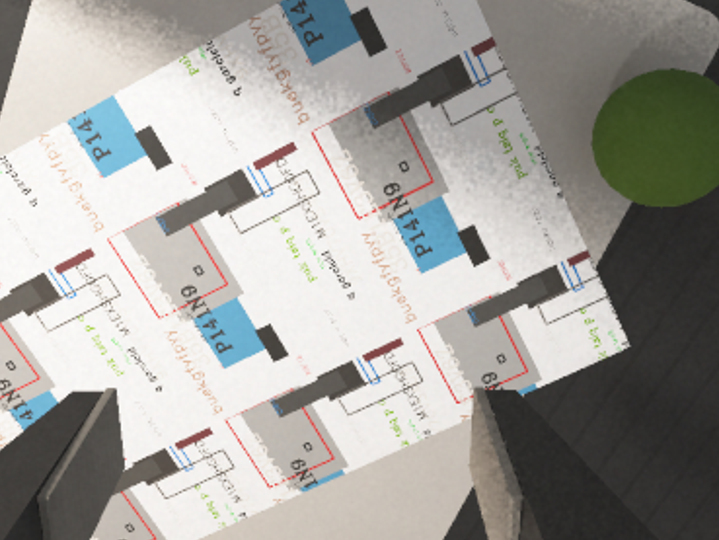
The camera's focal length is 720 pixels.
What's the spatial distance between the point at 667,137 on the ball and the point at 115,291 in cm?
24 cm.

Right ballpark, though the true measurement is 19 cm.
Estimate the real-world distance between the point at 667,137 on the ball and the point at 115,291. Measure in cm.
19 cm.

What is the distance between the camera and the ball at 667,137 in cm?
20 cm.

